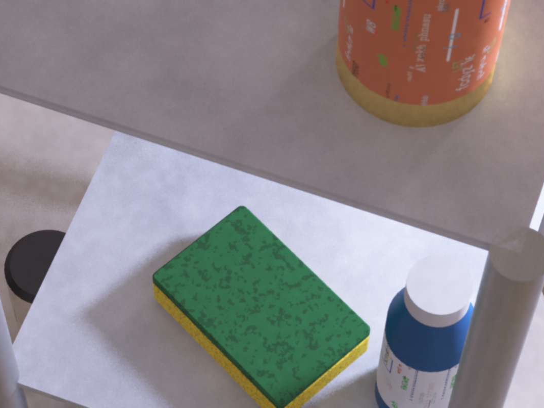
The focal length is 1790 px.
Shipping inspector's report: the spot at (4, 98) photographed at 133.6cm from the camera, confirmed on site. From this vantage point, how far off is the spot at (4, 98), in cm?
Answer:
133.6
